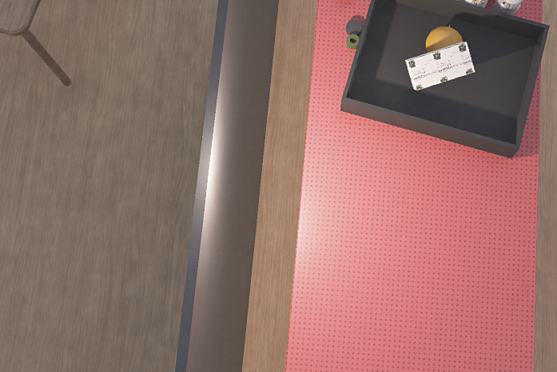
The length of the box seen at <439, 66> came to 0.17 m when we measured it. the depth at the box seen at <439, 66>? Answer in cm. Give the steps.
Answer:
True size = 17.0 cm (as stated)
Opposite edges: (410, 75), (470, 56)
Size in pixels = √((470 - 410)² + (75 - 56)²) = 63 px
Focal length ≈ 830 px
Distance = focal length × true size / size in pixels = 830 × 17.0 / 63 = 224.0 cm
